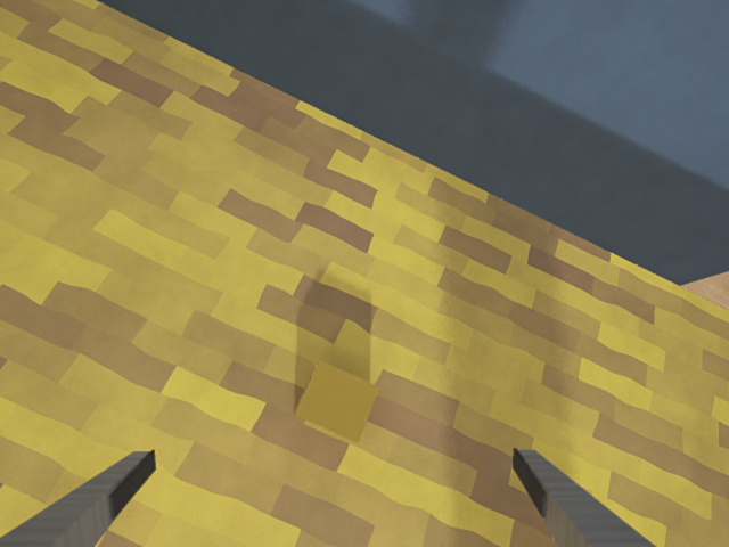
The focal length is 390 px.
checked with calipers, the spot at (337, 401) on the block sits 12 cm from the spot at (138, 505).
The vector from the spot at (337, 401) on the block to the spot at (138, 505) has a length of 12 cm.
